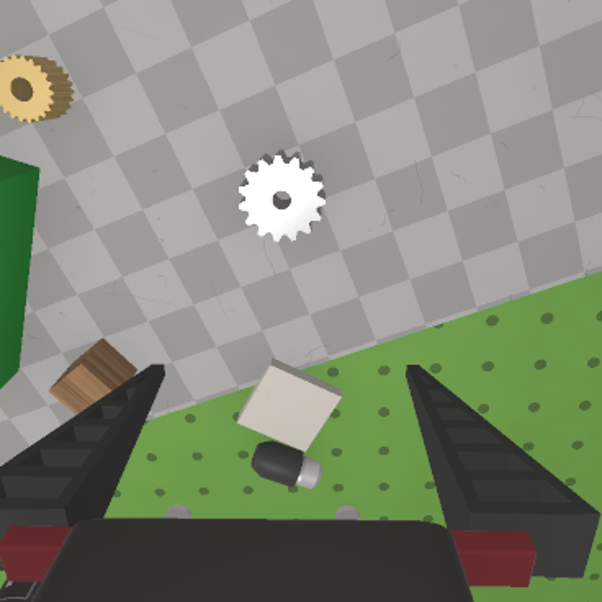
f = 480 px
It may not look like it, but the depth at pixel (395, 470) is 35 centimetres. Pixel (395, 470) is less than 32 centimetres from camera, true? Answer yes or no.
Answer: No
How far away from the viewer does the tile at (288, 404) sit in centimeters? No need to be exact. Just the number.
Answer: 32
